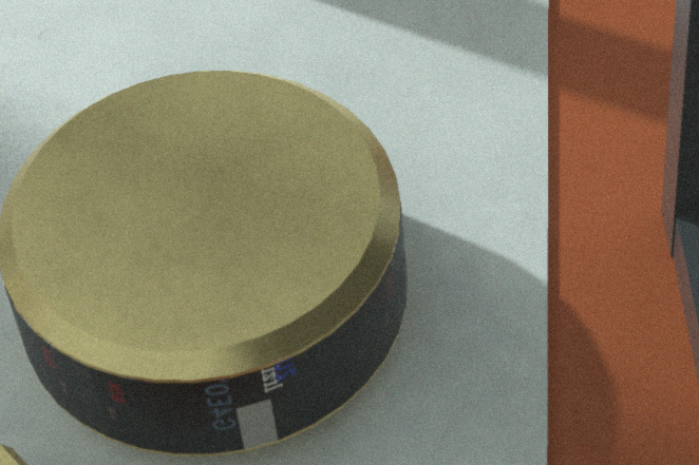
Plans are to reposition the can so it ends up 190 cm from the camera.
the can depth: 40.9 cm
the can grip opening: 8.2 cm
